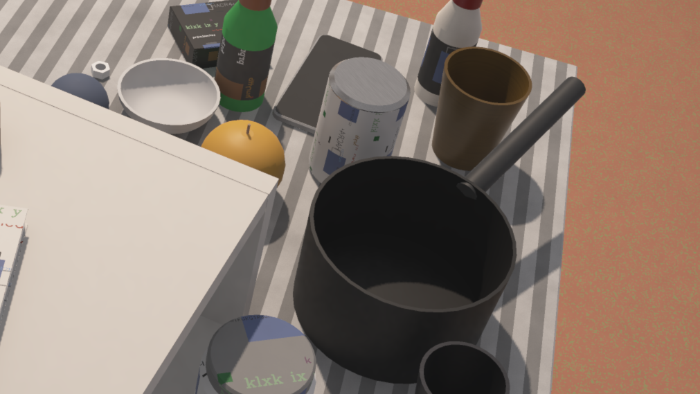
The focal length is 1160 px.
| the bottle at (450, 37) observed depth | 44.9 inches |
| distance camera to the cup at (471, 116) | 42.4 inches |
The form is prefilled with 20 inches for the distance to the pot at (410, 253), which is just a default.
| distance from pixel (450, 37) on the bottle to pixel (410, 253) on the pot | 9.3 inches |
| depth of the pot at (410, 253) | 40.8 inches |
